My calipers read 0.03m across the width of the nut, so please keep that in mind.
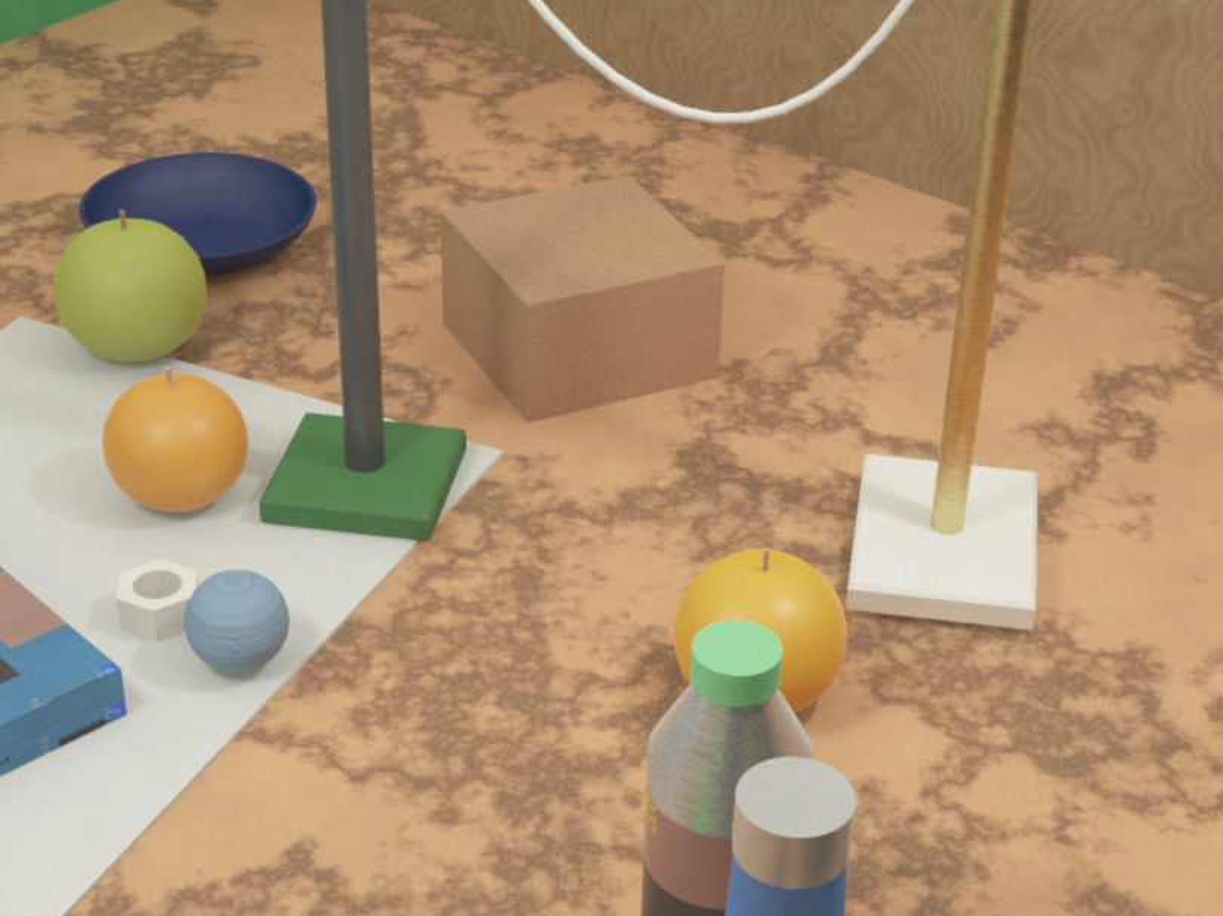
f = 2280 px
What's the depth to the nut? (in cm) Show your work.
Actual size ≈ 3.0 cm, as given
Opposite edges: (118, 587), (184, 608)
Apparent size = sqrt((184 - 118)^2 + (608 - 587)^2) = 69 px
Distance = focal length * actual size / apparent size = 2280 * 3.0 / 69 = 99.1 cm
